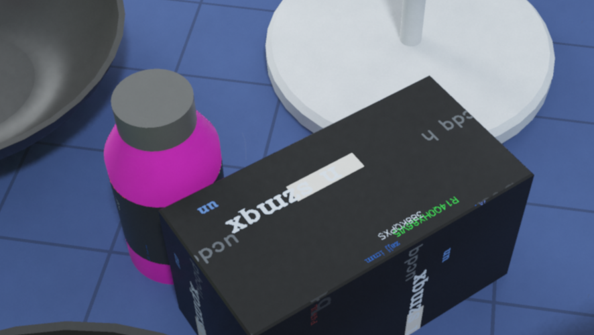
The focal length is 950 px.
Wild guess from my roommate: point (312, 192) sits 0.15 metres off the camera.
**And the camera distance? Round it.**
About 0.35 metres.

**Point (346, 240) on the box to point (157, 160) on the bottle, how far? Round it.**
About 0.08 metres.

